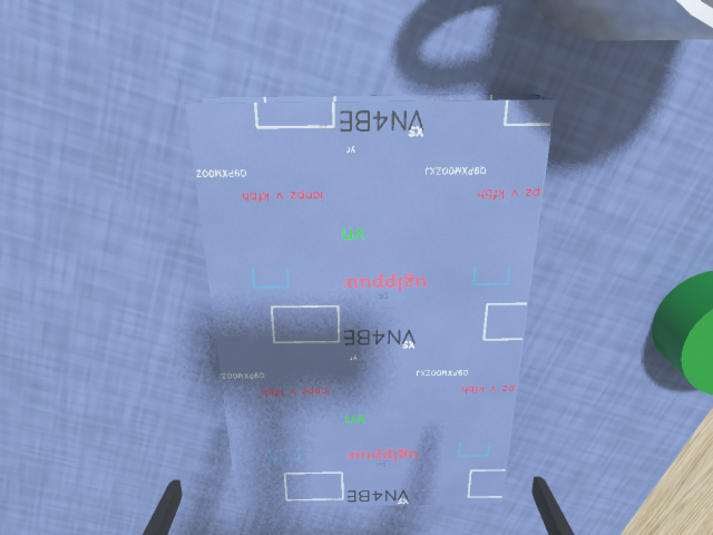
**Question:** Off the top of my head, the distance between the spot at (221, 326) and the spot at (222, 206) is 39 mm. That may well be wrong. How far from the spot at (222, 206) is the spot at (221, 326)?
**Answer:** ~50 mm

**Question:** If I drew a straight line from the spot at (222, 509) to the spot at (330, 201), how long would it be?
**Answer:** ~187 mm

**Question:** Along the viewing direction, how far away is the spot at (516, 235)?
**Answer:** ~199 mm

